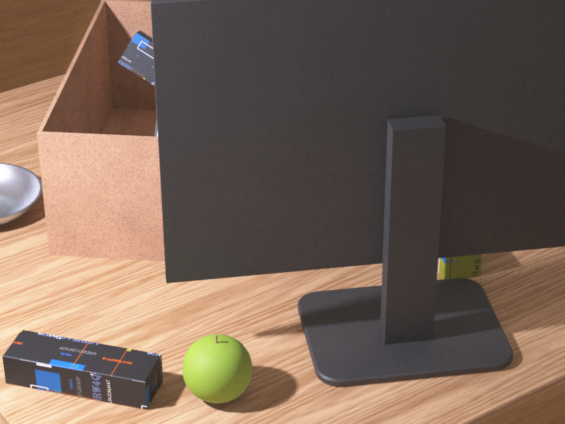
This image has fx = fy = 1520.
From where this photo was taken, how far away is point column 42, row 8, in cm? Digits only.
446

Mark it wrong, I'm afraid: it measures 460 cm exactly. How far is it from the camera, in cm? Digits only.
460

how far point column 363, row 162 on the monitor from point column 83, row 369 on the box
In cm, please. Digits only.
38

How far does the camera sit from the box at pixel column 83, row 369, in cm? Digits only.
165

